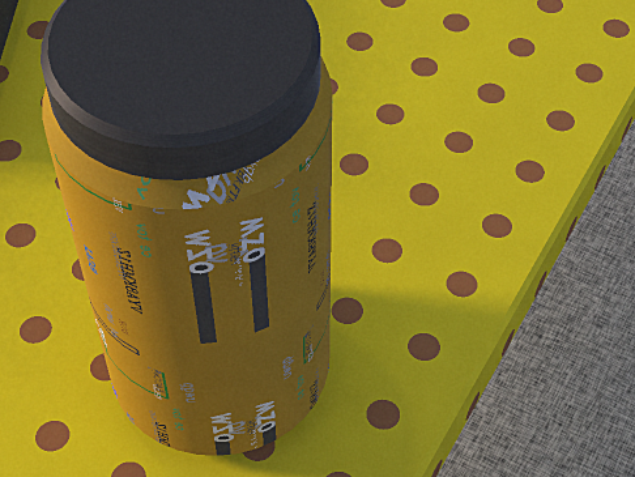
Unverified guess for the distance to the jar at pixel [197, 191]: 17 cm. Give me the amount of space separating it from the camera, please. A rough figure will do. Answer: 28 cm
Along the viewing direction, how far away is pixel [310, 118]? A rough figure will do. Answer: 29 cm
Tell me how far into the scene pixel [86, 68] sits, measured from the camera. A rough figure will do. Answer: 28 cm
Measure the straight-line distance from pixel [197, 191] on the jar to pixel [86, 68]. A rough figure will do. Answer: 4 cm
